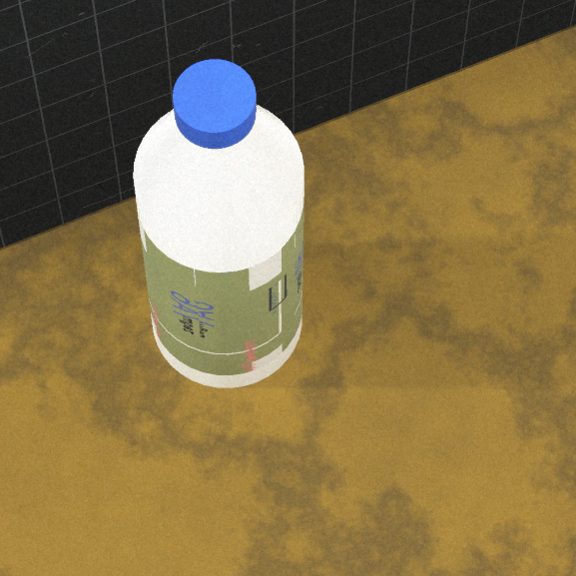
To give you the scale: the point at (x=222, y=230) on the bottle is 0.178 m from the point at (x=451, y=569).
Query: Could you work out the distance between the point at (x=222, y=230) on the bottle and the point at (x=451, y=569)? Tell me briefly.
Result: 0.178 m
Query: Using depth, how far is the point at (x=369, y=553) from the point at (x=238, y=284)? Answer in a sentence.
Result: It comes to 0.129 m.
